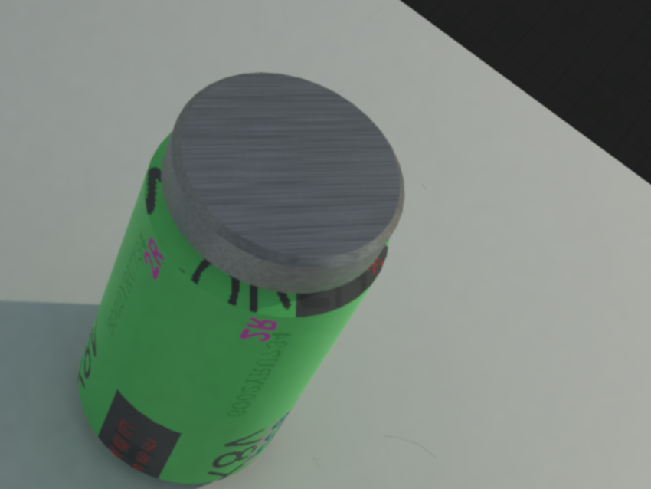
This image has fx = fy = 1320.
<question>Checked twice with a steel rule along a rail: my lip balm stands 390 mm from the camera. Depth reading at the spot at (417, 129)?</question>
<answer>525 mm</answer>
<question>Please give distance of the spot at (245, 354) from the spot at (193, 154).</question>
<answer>55 mm</answer>
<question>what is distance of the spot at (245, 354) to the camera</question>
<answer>338 mm</answer>
